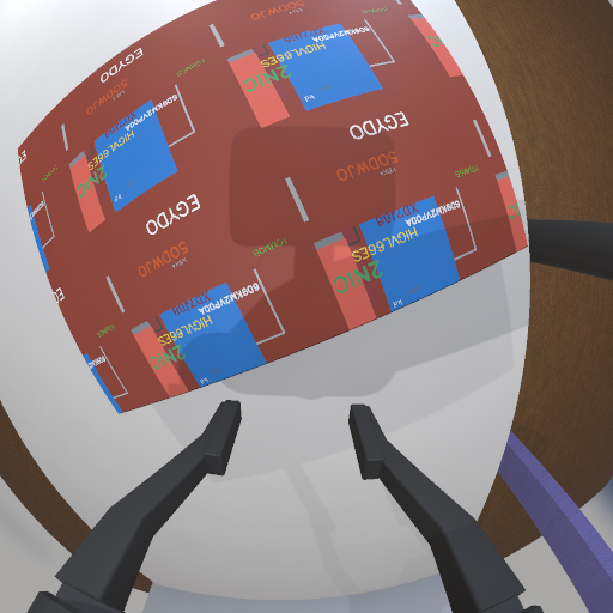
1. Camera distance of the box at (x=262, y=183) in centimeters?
9.4 cm
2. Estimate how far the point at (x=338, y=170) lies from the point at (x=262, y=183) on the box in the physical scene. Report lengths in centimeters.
2.8 cm
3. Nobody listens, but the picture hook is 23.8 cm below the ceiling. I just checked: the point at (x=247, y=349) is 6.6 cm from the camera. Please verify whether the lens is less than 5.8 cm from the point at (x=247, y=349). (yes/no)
no
